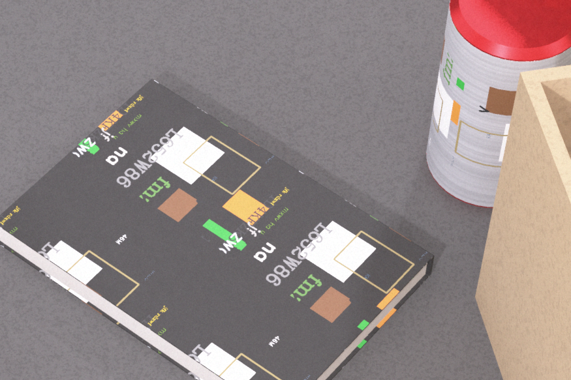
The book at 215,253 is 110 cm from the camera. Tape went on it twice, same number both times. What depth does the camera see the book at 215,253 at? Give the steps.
Distance ≈ 110.0 cm (your figure)
Answer: 110.0 cm
